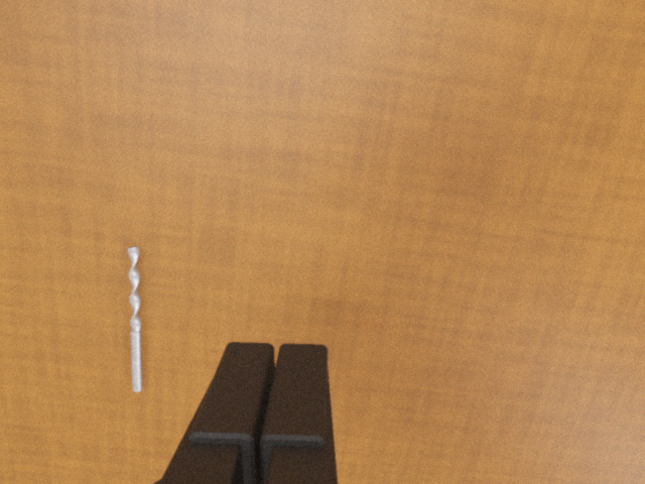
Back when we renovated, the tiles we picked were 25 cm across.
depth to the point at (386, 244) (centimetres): 13.7
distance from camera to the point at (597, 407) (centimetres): 15.7
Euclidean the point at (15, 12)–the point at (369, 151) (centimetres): 10.3
